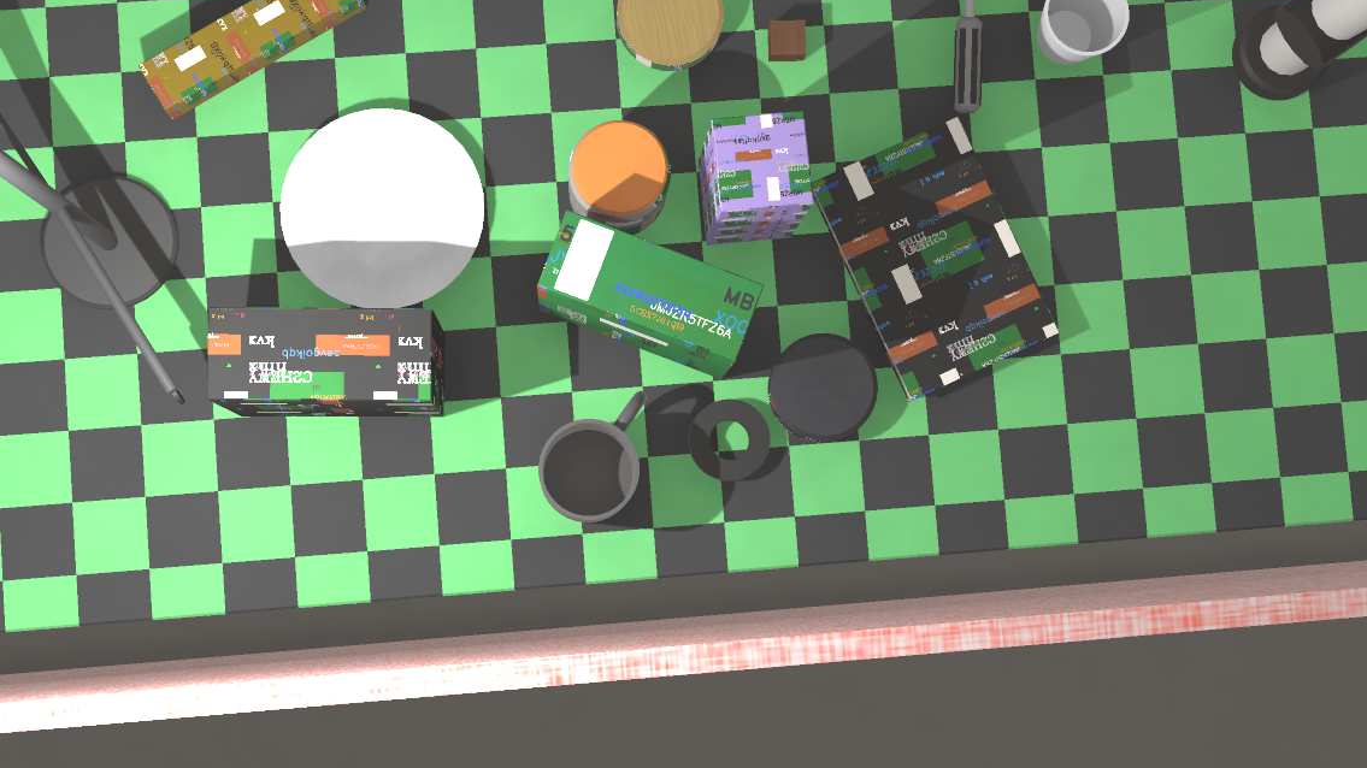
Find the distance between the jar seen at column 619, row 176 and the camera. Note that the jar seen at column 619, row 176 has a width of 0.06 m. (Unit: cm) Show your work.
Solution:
True size = 6.0 cm, as given
Endpoints: (571, 155), (667, 191)
Apparent size = √((667 - 571)² + (191 - 155)²) = 103 px
Focal length ≈ 2780 px
Distance from the camera = focal length · true size / apparent size = 2780 · 6.0 / 103 = 161.9 cm
